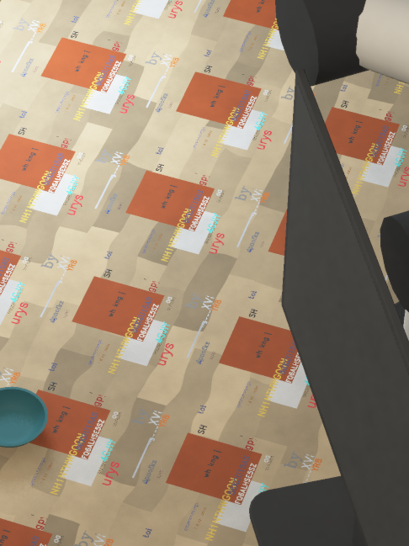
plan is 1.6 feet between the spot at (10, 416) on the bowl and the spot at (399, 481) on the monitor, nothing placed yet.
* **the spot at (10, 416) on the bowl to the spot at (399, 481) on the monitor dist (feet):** 1.8
